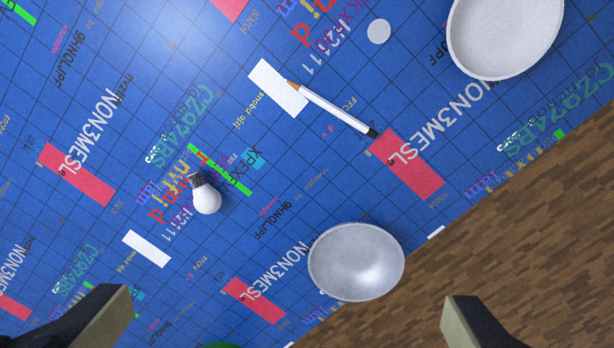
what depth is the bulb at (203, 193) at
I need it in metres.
Estimated at 0.319 m.
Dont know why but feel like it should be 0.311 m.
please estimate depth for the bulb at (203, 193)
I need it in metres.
The depth is 0.319 m.
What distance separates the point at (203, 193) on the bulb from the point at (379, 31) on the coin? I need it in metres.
0.239 m
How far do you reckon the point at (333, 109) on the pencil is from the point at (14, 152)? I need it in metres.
About 0.374 m, straight-line.
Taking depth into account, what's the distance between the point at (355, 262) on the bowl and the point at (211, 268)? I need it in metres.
Looks like 0.189 m.
